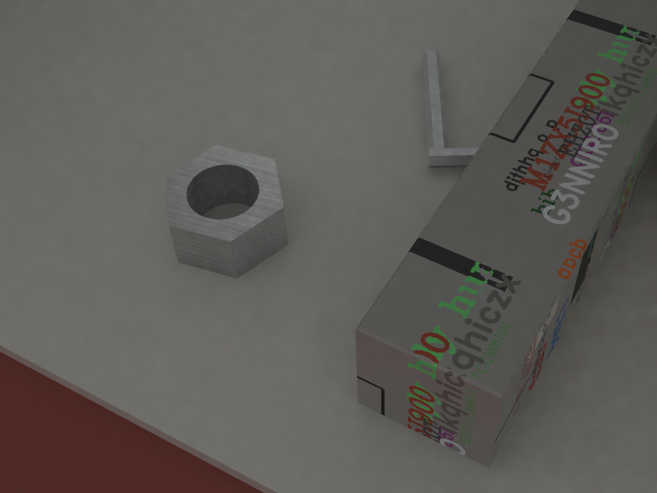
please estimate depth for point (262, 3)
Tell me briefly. The depth is 43.2 cm.
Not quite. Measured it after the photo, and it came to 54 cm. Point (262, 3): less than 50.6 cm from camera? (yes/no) no
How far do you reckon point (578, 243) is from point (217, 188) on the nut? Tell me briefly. I get 16.3 cm.
